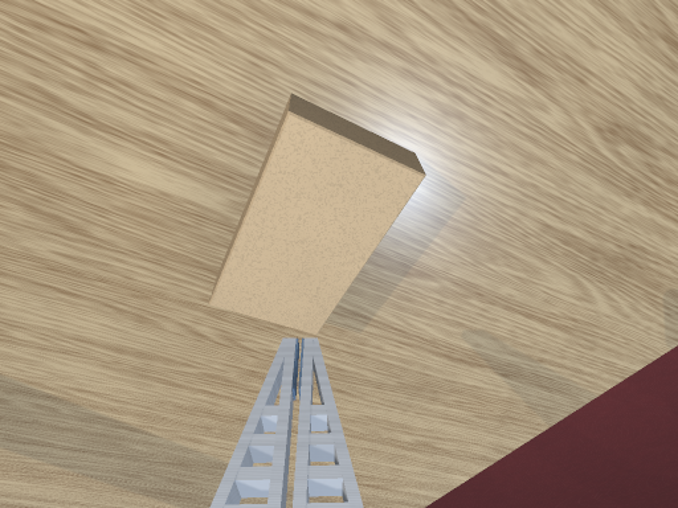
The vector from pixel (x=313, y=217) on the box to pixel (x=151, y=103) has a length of 3 inches.
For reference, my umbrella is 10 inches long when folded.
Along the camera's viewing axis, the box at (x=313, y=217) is 6 inches out.
